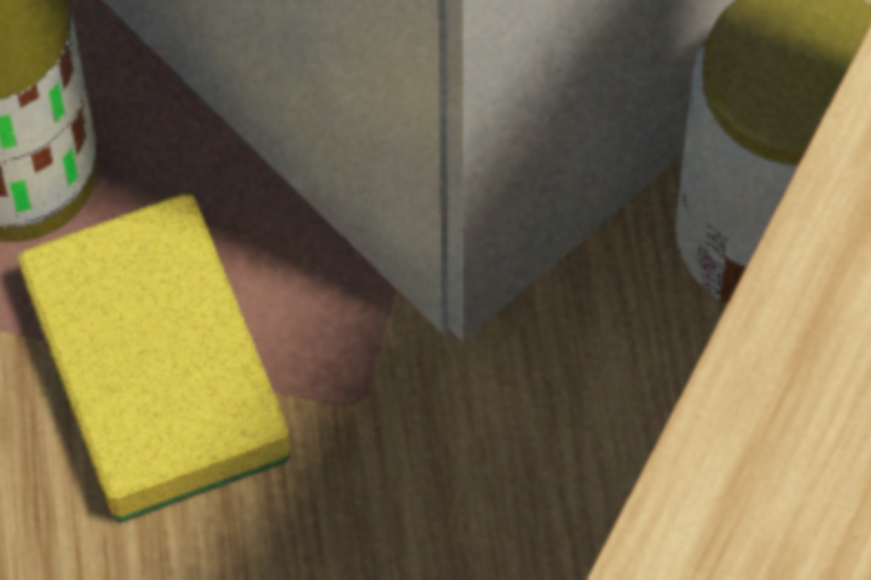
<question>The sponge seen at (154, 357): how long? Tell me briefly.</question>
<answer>I'd say 11 cm.</answer>
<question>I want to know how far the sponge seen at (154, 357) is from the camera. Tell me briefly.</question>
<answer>I'd estimate 142 cm.</answer>
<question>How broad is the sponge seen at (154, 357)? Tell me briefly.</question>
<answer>I'd say 7 cm.</answer>
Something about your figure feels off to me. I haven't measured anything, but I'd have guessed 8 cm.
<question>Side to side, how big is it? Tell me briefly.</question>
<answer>About 7 cm across.</answer>
